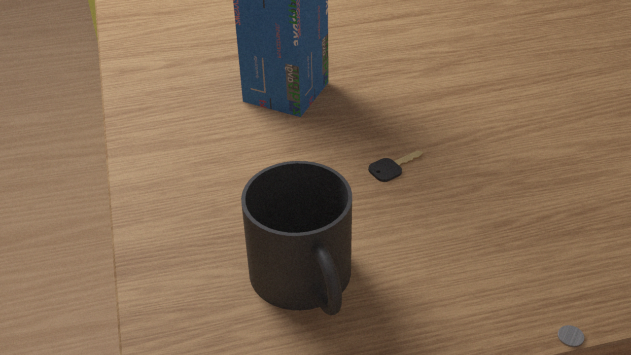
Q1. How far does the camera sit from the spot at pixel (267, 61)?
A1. approximately 76 cm

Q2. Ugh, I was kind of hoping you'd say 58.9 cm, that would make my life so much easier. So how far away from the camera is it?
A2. approximately 76 cm

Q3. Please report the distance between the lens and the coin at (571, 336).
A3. approximately 57.8 cm

